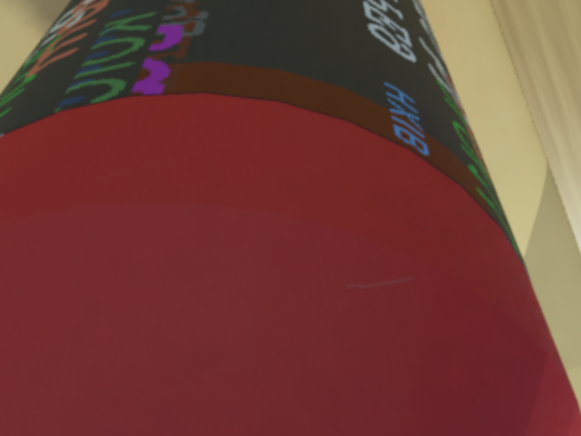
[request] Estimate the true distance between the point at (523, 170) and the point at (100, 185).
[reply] 4.6 in
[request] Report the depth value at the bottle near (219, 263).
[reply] 1.4 in
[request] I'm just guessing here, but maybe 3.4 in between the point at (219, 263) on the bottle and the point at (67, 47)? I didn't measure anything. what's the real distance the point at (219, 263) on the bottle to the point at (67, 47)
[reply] 1.3 in
